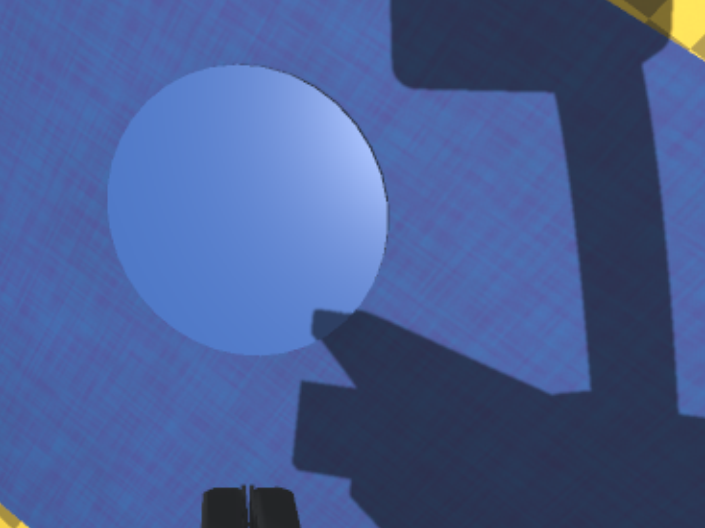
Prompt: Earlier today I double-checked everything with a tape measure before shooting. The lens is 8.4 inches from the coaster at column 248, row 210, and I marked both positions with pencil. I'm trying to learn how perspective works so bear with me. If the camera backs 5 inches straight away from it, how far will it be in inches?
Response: 13.4

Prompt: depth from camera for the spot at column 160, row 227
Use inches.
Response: 8.7

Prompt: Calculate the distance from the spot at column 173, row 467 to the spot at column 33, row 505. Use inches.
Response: 3

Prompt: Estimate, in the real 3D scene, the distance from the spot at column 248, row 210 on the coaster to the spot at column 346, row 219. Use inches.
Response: 1.3

